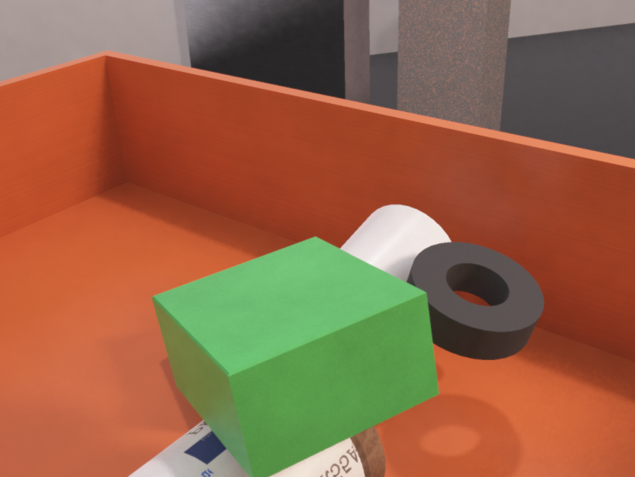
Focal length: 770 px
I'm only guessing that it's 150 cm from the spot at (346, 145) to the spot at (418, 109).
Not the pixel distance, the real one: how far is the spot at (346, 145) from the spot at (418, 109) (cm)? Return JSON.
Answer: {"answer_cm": 232.9}
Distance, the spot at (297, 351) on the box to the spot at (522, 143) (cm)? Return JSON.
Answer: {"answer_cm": 23.8}
